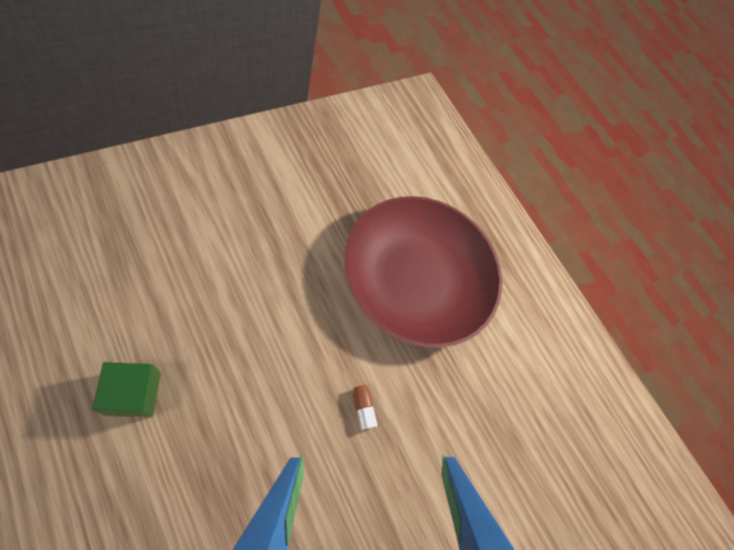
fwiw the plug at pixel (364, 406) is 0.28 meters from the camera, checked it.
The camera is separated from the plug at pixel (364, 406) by 0.28 meters.
